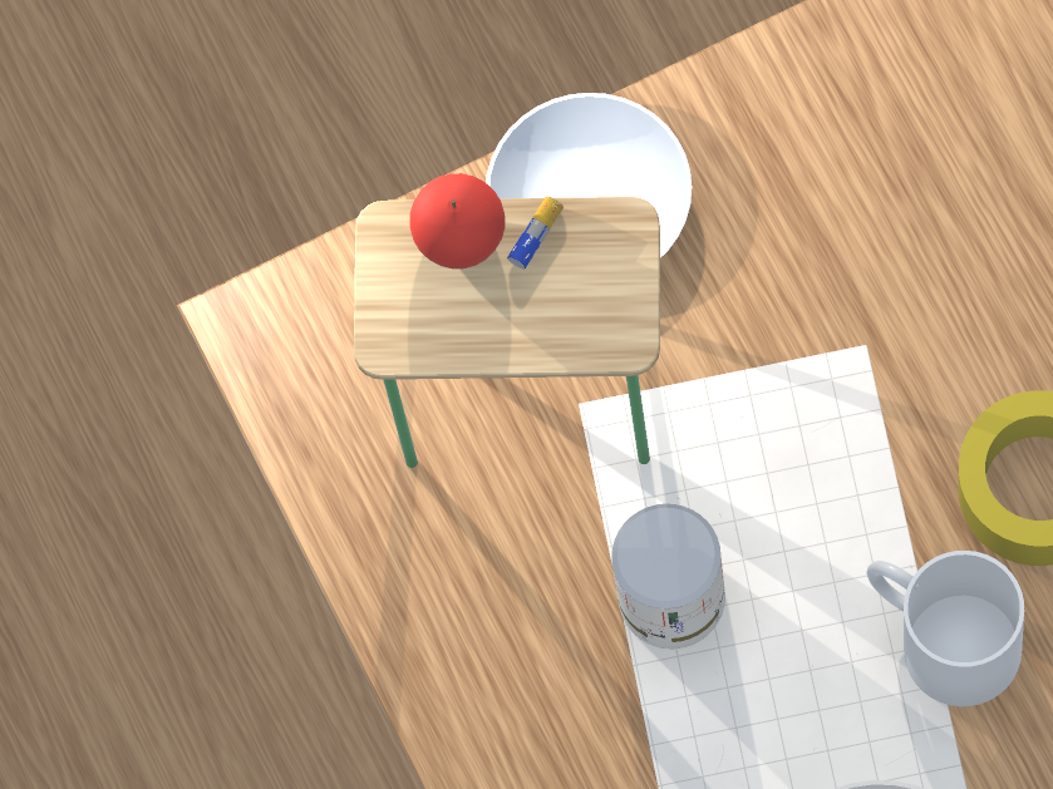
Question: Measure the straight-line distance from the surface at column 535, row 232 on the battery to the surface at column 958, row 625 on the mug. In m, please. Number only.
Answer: 0.42

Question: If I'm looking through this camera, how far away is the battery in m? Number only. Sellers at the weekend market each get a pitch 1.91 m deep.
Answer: 3.92

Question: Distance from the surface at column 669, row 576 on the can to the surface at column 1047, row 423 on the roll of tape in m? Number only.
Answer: 0.3

